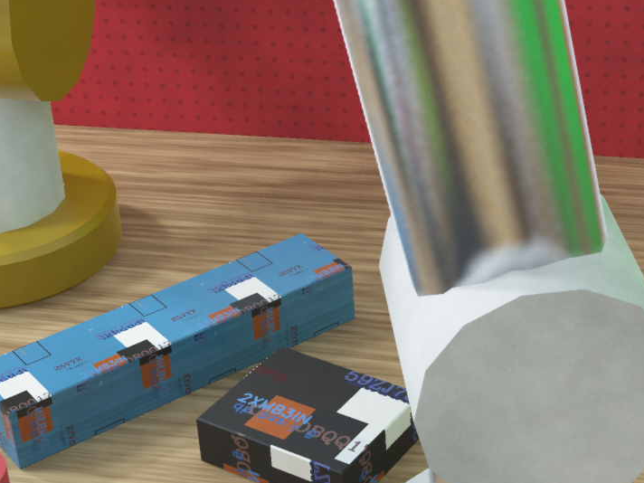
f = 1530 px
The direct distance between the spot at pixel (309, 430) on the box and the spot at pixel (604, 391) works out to 9 inches.
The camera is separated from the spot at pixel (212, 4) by 39 inches.
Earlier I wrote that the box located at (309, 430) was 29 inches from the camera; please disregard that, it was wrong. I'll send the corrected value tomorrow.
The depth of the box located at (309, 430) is 28 inches.
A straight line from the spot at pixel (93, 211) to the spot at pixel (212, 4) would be 7 inches long.
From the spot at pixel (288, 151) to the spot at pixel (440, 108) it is 21 inches.
